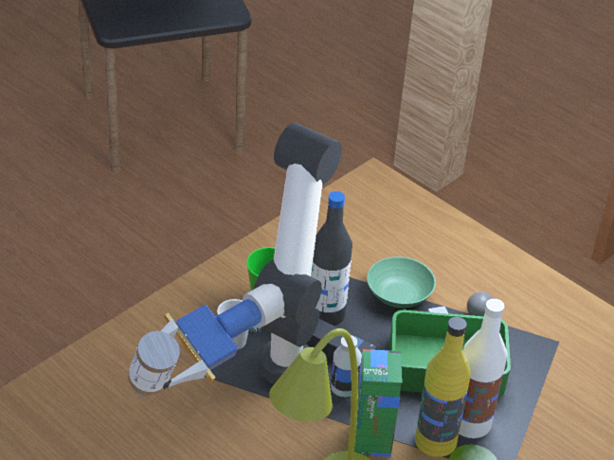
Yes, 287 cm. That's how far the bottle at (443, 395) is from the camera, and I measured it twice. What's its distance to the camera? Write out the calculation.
Distance ≈ 287.0 cm (as stated)
There's nothing to calculate: the depth is 287.0 cm.
